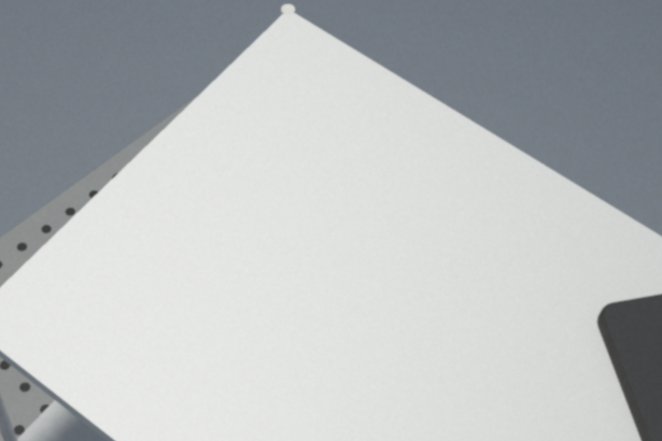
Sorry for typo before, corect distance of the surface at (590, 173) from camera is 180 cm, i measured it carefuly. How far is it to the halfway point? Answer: 90 cm
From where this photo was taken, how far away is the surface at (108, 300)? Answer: 47.7 cm
